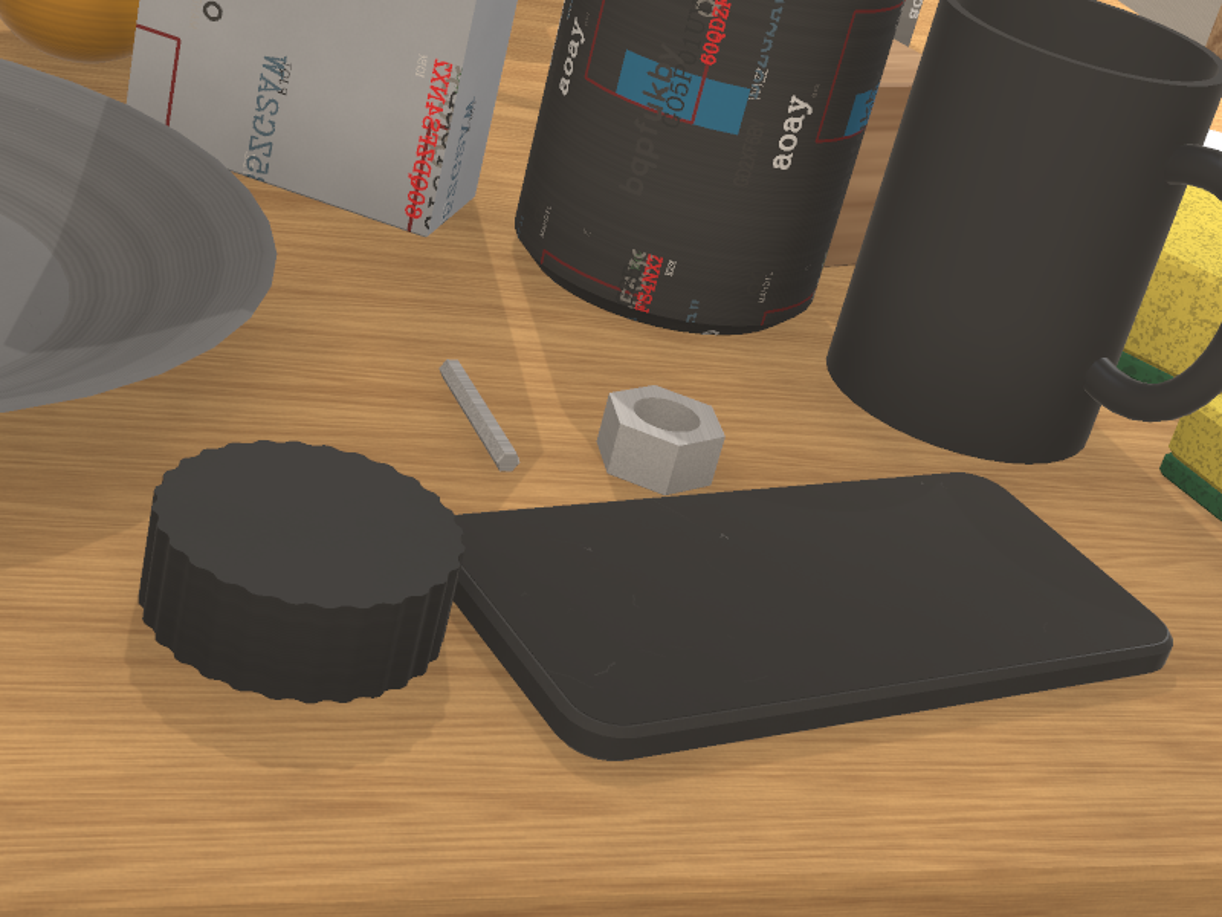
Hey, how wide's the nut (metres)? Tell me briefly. That'd be about 0.028m.
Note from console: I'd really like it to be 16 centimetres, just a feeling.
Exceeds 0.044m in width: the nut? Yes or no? no
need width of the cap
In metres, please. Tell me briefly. My estimate is 0.058m.
